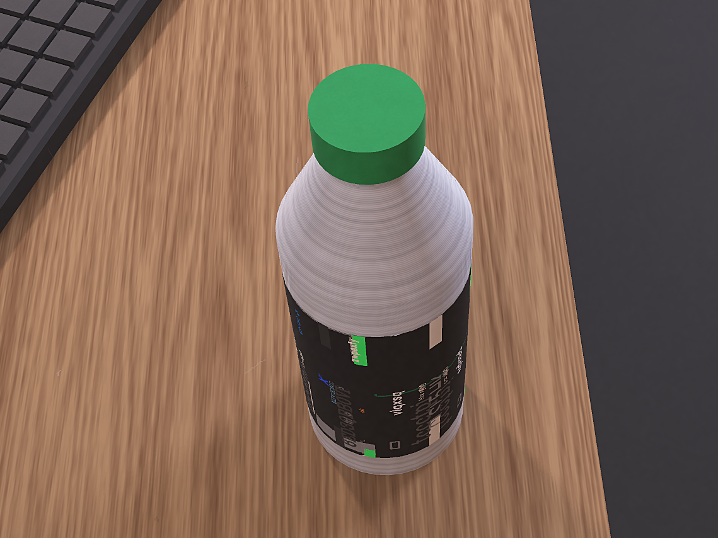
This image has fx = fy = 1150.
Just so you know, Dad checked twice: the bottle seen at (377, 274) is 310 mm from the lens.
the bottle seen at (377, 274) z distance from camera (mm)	310
